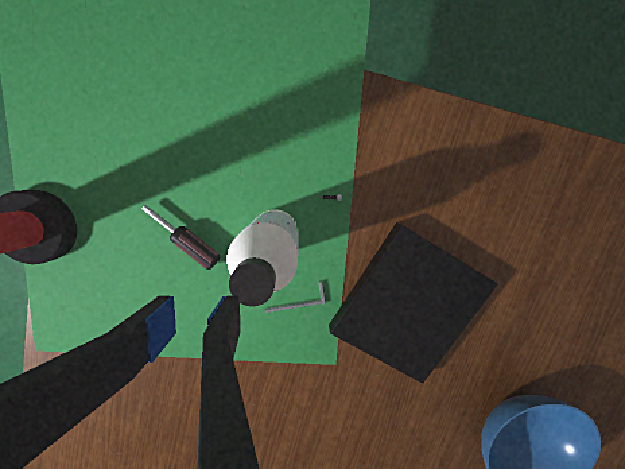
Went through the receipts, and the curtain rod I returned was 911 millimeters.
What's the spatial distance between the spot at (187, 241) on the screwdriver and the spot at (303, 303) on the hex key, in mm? approx. 166 millimeters
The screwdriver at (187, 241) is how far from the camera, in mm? approx. 321 millimeters
